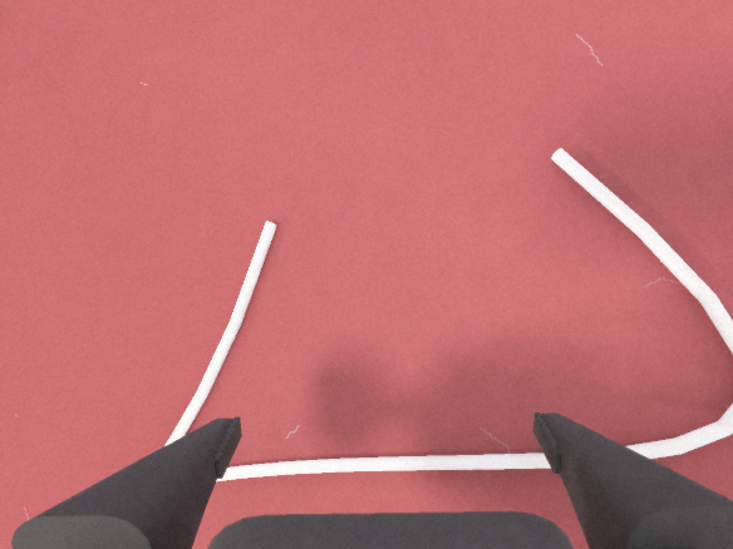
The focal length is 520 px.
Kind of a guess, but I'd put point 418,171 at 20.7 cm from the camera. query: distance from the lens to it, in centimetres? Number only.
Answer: 16.2
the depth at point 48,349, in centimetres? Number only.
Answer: 20.6
